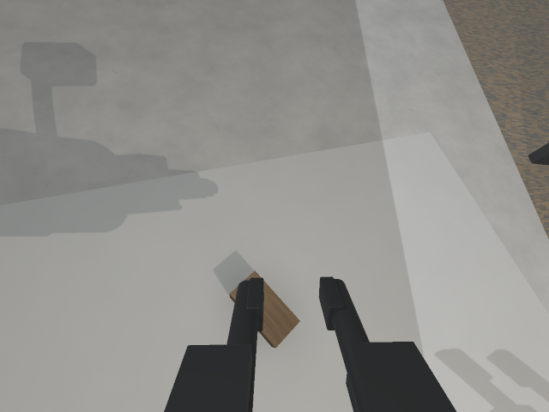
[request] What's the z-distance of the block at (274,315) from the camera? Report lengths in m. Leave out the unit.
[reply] 0.209
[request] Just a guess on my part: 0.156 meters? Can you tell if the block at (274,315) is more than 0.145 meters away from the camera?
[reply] yes
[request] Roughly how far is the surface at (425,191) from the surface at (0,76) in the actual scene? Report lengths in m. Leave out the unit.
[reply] 0.503
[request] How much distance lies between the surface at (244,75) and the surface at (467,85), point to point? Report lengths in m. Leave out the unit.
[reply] 0.342
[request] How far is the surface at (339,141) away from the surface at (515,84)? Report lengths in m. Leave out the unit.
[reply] 1.848
